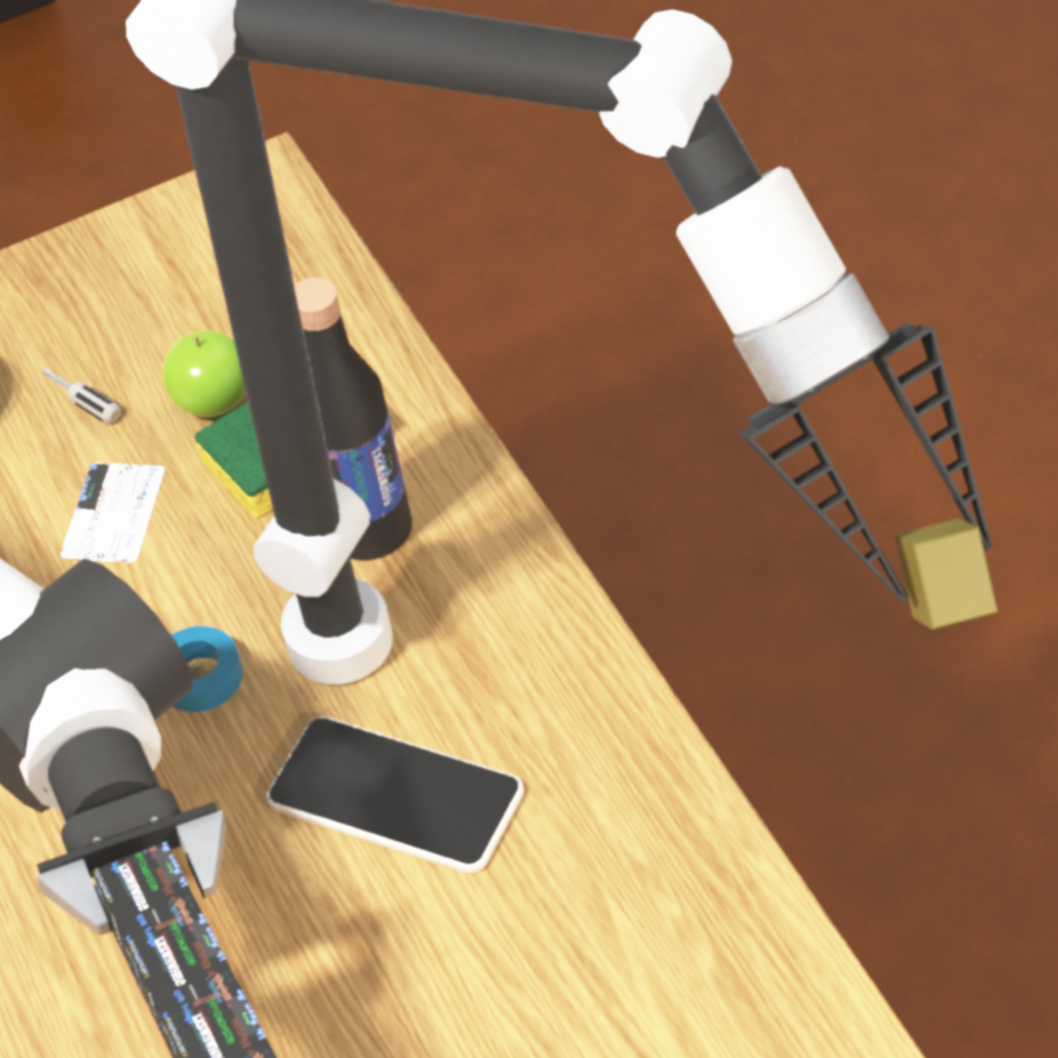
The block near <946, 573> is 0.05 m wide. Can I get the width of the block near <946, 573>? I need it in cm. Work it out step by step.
Physical size ~ 5.0 cm (your figure)
Answer: 5.0 cm
